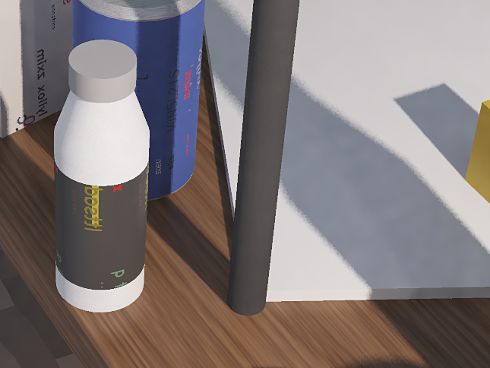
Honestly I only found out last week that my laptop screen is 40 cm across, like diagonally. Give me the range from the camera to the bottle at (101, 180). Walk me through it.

Physical size: about 4.3 cm
Edges: (54, 176), (147, 176)
Size in pixels = 147 - 54 = 93 px
Focal length: about 1470 px
Distance from the camera = focal length * physical size / size in pixels = 1470 * 4.3 / 93 = 68.0 cm
